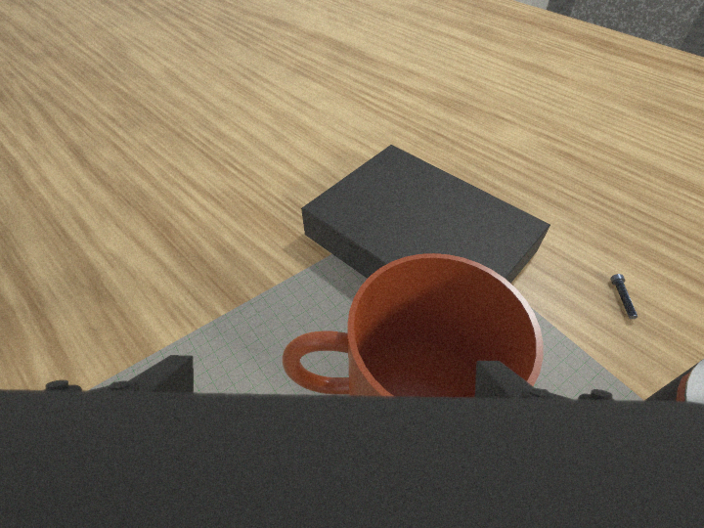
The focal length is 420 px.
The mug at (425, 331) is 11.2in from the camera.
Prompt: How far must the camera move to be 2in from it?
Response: That would be 9.2in.

